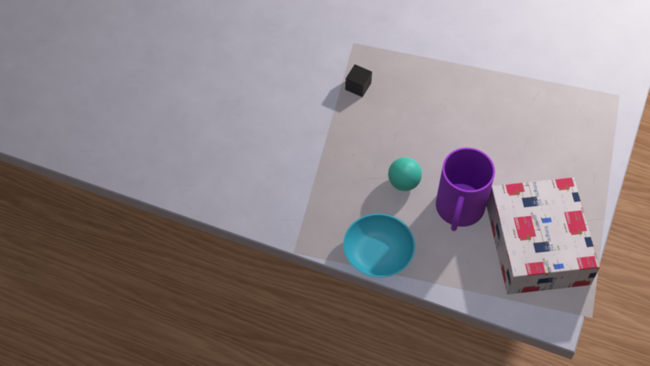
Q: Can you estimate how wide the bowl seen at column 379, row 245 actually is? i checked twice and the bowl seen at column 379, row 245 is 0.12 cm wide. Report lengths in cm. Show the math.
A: 0.12 cm can't be right, so I'll go by the picture.
Distance ≈ 180.6 cm
Opposite edges: (343, 245), (415, 245)
Apparent size = 415 - 343 = 72 px
Focal length ≈ 1120 px
Real size = distance * apparent size / focal length = 180.6 * 72 / 1120 = 11.6 cm
